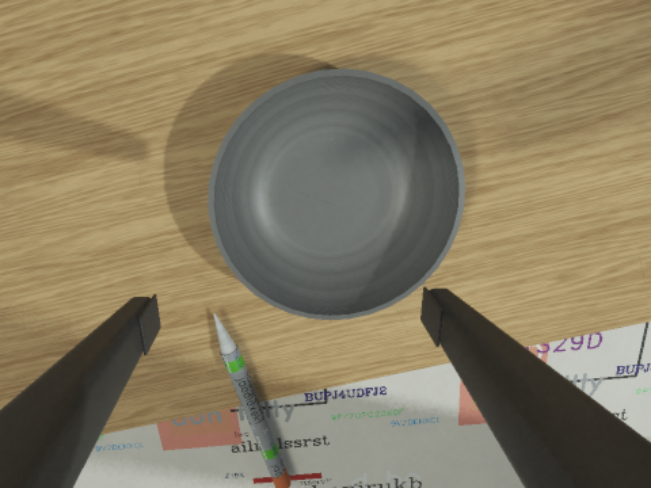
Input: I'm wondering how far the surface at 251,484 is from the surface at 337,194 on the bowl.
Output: ~23.2 centimeters.
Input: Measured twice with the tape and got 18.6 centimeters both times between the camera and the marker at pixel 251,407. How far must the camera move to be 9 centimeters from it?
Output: 9.6 centimeters.
